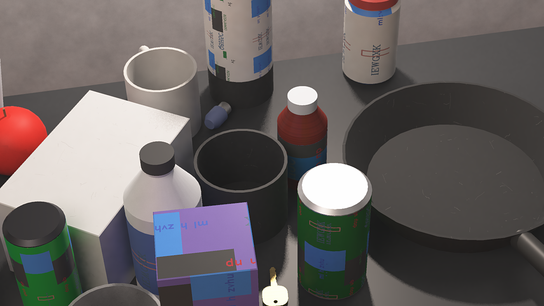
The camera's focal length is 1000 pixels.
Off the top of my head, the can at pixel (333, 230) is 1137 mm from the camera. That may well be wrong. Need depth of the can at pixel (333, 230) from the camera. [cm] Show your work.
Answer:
Real size: about 6.4 cm
Edges: (297, 231), (368, 231)
Apparent size = 368 - 297 = 71 px
Distance from the camera = focal length * real size / apparent size = 1000 * 6.4 / 71 = 90.1 cm
